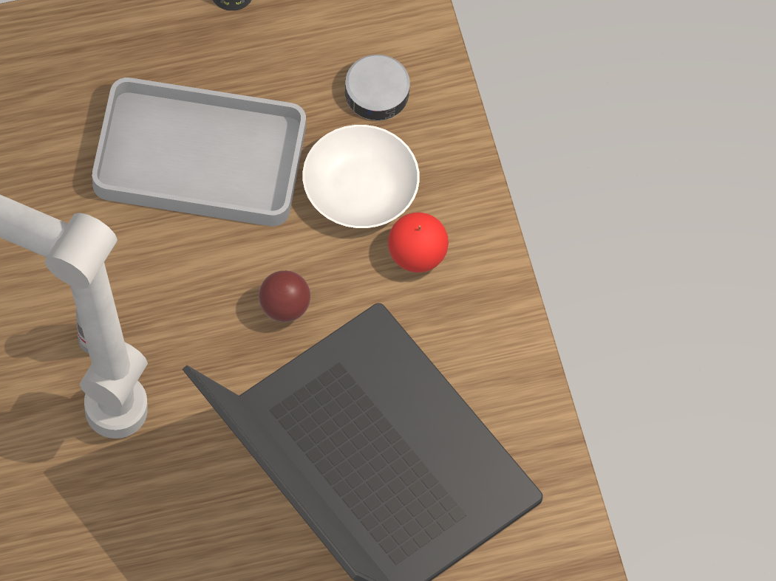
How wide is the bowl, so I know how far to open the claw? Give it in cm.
15
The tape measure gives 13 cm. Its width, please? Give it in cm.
13
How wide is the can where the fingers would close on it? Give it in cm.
7
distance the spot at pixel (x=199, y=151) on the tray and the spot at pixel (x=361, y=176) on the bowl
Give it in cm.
19
